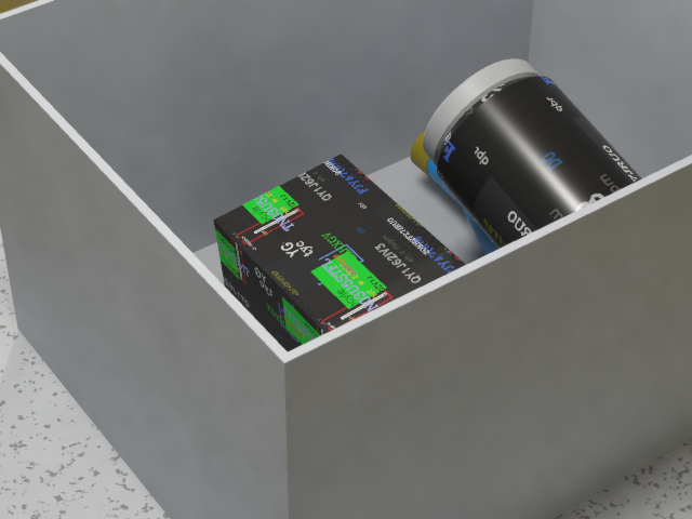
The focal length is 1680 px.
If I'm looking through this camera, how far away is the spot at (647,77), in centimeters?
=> 106.3 cm
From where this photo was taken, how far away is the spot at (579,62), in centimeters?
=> 111.6 cm
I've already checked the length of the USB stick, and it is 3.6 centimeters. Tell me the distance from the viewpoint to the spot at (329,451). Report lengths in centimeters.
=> 75.1 cm
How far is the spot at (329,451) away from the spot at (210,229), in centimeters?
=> 34.4 cm
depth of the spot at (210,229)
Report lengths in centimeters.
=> 106.9 cm
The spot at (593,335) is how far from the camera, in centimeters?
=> 83.1 cm
